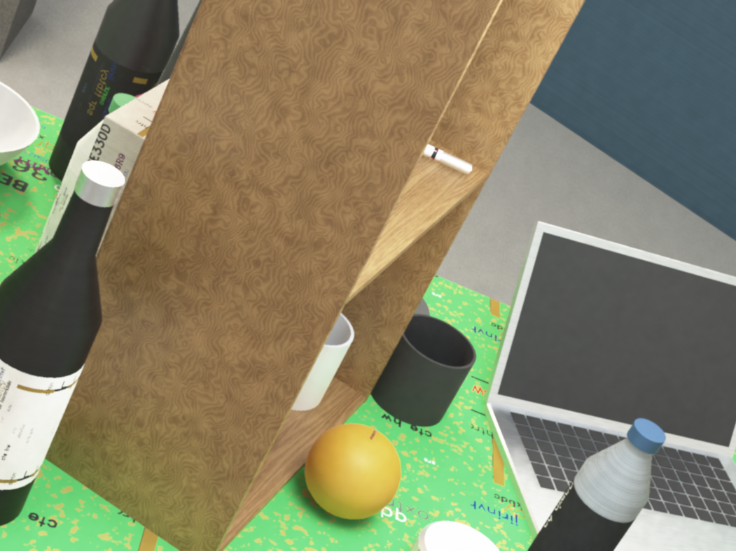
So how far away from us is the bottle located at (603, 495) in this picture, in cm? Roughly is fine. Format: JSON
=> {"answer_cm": 133}
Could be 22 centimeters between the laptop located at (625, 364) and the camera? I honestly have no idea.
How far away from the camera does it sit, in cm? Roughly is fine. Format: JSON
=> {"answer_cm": 166}
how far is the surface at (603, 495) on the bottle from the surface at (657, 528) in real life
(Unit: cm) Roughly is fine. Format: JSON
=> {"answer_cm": 25}
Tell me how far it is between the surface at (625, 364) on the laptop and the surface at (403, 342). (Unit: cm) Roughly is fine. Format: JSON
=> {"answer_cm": 28}
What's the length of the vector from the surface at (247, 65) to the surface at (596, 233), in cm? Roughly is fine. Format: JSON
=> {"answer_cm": 330}
